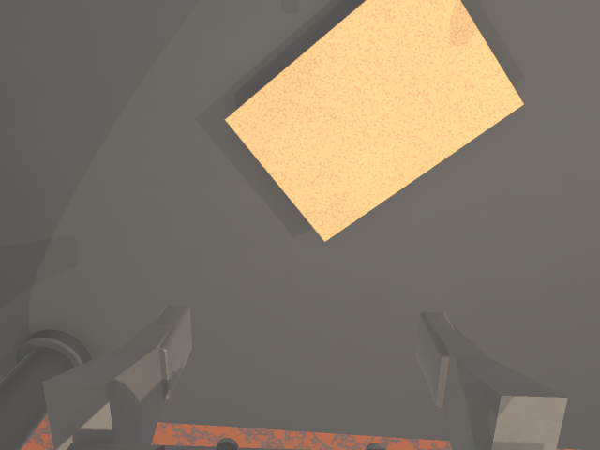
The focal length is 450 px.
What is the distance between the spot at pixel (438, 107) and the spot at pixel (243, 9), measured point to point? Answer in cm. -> 20.5 cm
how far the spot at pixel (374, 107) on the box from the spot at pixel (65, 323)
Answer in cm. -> 46.3 cm
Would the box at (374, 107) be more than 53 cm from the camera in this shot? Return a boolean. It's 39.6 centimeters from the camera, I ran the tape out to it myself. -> false
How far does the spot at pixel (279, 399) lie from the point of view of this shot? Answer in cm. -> 58.7 cm
